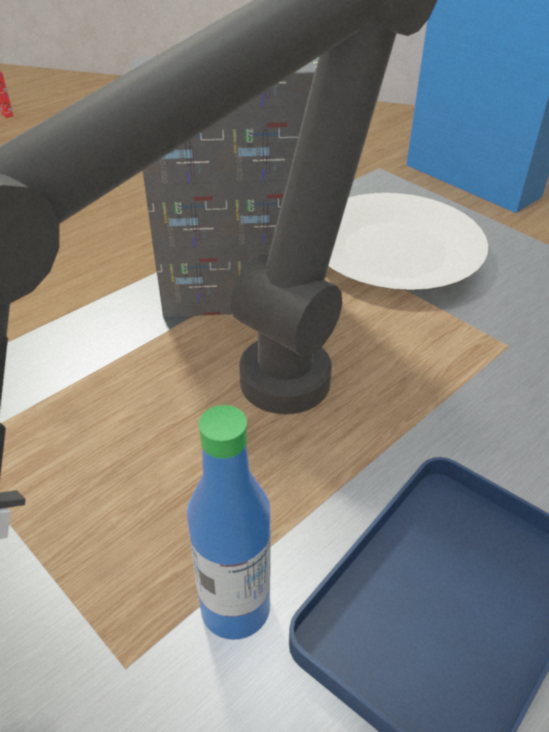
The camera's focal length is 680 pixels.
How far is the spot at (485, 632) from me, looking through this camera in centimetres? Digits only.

56

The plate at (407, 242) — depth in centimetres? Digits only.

99.2

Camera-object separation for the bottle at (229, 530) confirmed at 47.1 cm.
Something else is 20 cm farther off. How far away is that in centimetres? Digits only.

67.1

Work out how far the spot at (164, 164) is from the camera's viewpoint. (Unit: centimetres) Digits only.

74.7

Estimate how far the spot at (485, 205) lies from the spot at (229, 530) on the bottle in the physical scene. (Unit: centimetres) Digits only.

259.6

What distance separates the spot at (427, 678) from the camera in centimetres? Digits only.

54.7

